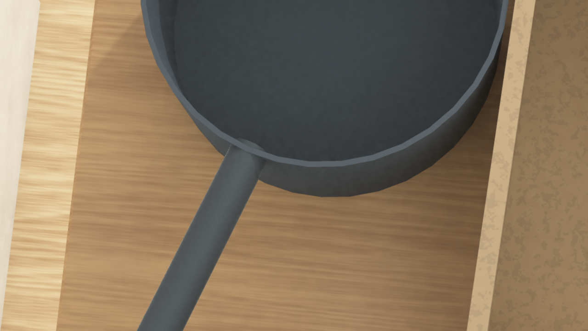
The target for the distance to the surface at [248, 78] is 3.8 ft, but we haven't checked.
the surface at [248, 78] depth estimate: 4.9 ft.
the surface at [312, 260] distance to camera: 4.8 ft.
